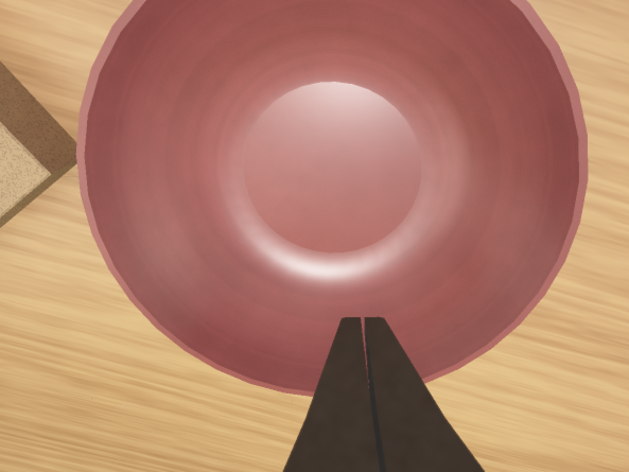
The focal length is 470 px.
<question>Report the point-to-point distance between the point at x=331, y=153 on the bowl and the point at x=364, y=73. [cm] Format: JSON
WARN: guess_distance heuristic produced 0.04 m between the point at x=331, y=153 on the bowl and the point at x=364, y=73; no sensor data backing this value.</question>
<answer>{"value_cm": 3.6}</answer>
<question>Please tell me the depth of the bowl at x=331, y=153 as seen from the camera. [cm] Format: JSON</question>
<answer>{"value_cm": 20.9}</answer>
